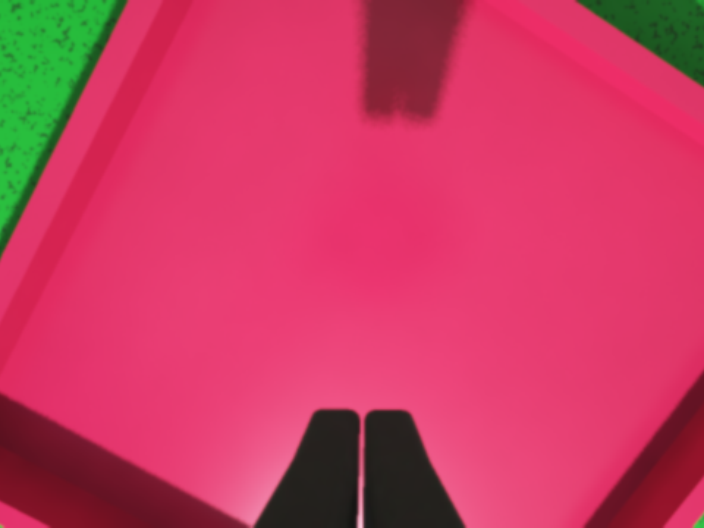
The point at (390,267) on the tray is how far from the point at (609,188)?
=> My estimate is 0.068 meters.
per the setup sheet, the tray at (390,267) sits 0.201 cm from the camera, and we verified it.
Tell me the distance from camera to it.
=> 0.201 cm can't be right. It looks like about 0.201 meters.
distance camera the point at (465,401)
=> About 0.21 meters.
